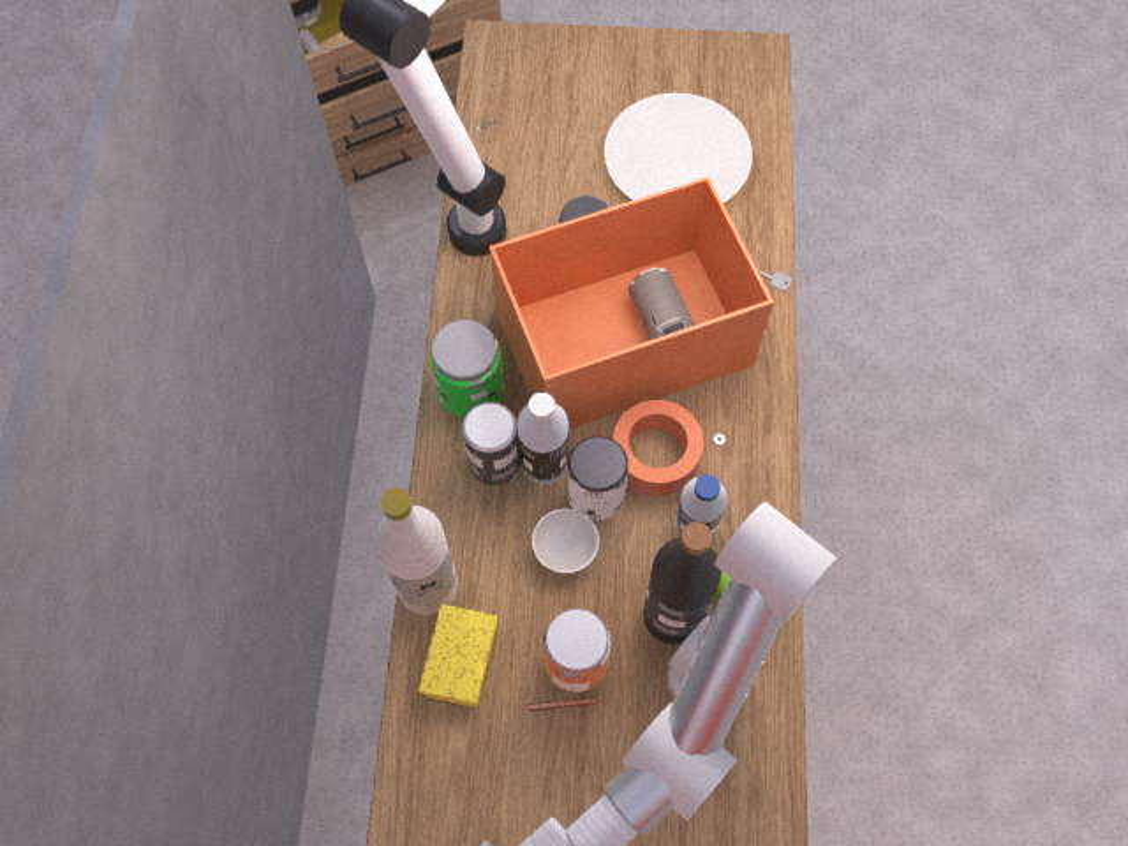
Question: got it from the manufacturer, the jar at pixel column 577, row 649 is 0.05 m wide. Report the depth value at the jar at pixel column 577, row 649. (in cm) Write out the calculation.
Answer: Physical size ≈ 5.0 cm, as given
Endpoints: (543, 650), (608, 650)
Size in the image = 608 - 543 = 65 px
Focal length ≈ 1190 px
Distance = focal length · physical size / size in the image = 1190 · 5.0 / 65 = 91.5 cm
